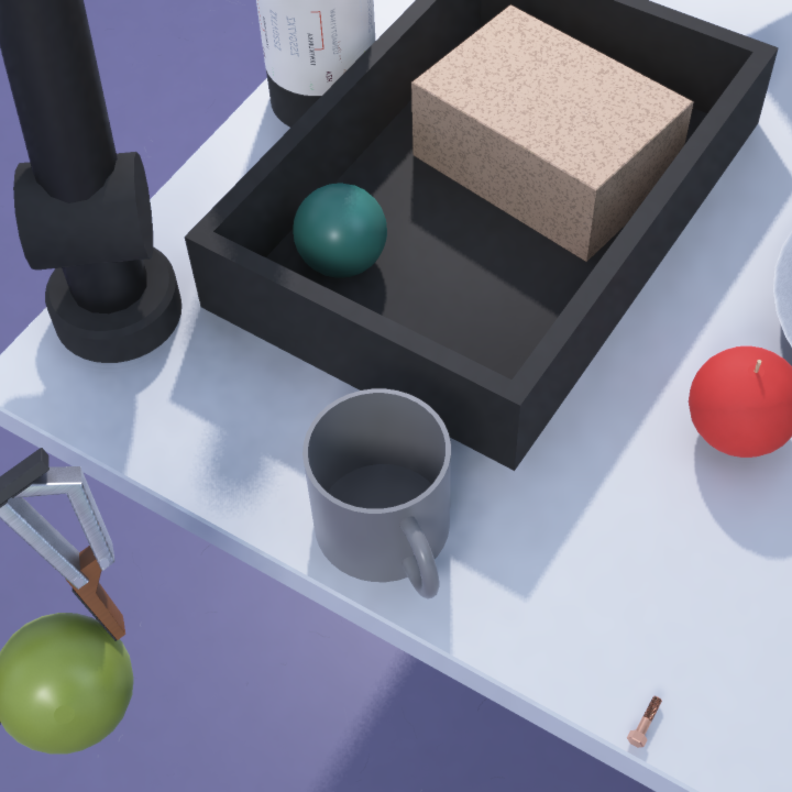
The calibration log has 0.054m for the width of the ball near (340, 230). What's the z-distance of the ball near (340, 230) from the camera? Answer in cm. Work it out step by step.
Real span ≈ 5.4 cm (as stated)
Endpoints: (294, 230), (386, 230)
Span in pixels = 386 − 294 = 92 px
Focal length ≈ 1310 px
Distance from the camera = focal length × real span ÷ span in pixels = 1310 × 5.4 ÷ 92 = 76.9 cm
